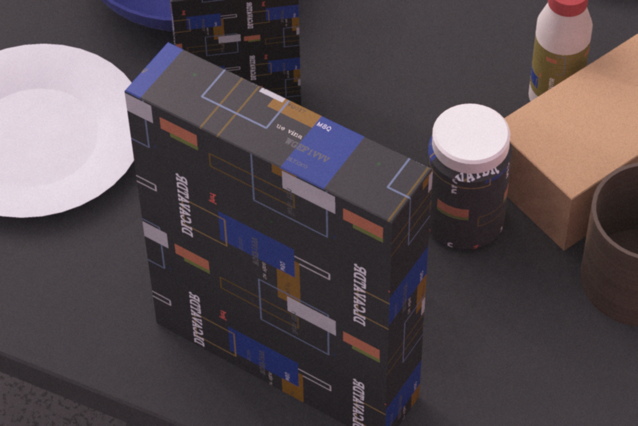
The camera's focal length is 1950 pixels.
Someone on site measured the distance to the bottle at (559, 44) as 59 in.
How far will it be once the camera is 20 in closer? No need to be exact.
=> 39 in.
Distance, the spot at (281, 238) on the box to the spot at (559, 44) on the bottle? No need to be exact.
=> 14 in.
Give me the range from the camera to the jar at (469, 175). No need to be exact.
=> 56 in.
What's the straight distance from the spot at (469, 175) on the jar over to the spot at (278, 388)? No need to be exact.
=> 8 in.
